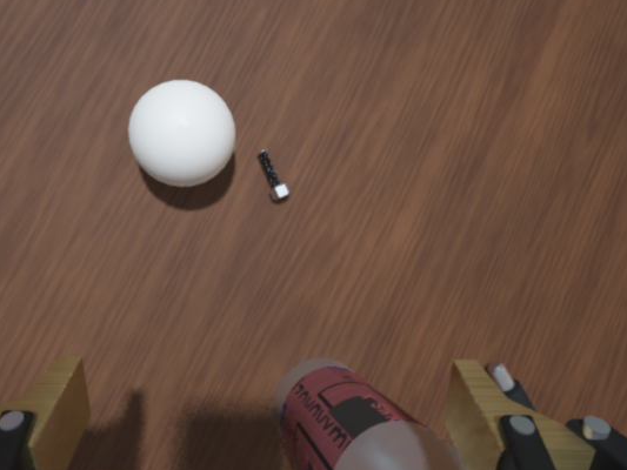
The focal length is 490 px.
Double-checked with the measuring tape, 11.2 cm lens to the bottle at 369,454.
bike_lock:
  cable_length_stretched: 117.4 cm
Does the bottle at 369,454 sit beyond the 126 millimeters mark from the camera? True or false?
false
